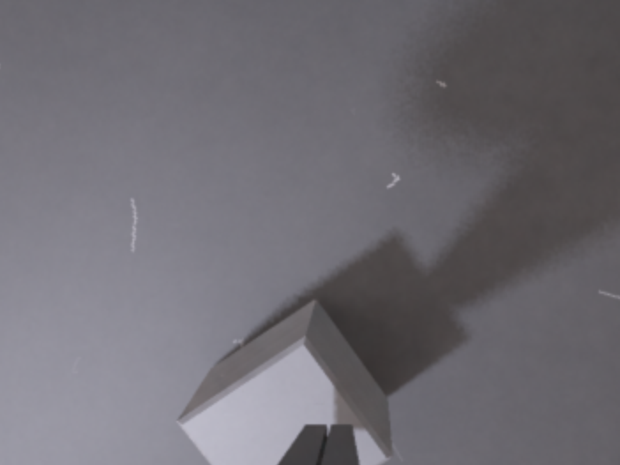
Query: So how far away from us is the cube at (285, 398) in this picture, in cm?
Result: 14.5 cm.
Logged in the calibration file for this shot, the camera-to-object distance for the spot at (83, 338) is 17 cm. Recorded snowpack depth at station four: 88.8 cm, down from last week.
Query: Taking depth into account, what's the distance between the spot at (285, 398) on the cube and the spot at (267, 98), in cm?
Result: 7 cm.
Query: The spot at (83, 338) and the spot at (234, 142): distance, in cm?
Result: 6.2 cm.
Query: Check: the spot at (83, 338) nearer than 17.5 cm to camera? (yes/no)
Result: Yes.
